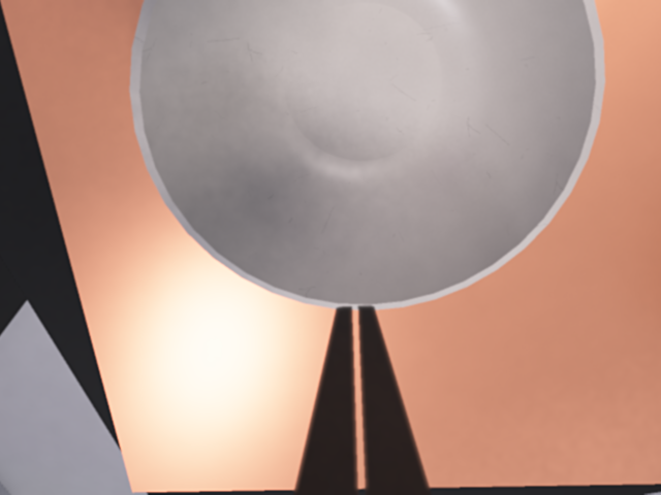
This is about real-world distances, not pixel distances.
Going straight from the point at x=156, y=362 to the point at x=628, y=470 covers 30.7 centimeters.
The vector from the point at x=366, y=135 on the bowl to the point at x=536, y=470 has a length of 25.8 centimeters.
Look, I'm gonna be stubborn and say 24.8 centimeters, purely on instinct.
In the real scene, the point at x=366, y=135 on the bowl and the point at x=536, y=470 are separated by 25.8 centimeters, point to point.
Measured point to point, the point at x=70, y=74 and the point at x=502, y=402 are 27.7 centimeters apart.
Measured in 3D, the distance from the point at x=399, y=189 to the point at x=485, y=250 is 4.7 centimeters.
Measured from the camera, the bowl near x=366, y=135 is 23.6 centimeters away.
